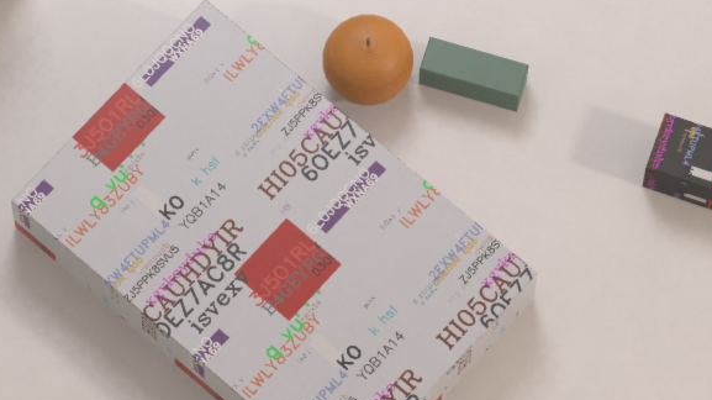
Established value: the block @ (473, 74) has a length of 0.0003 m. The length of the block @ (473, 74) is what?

About 0.07 m, going by the photo. Is 0.0003 m a typo?

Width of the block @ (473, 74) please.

0.03 m

